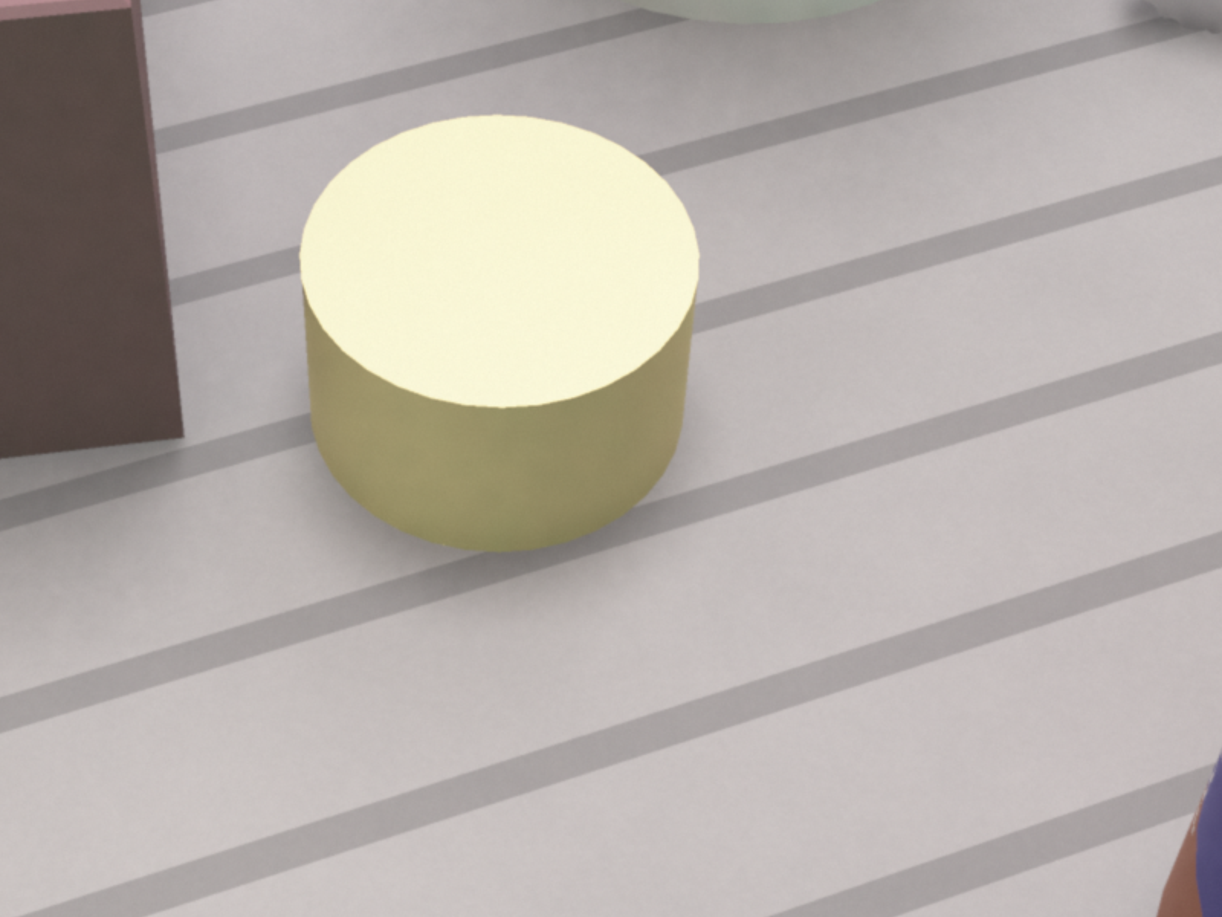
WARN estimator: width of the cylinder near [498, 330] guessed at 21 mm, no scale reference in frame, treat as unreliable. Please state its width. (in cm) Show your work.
Depth ≈ 24.4 cm
Endpoints: (306, 333), (691, 333)
Size in pixels = 691 − 306 = 385 px
Focal length ≈ 2550 px
True size = depth × size in pixels / focal length = 24.4 × 385 / 2550 = 3.7 cm
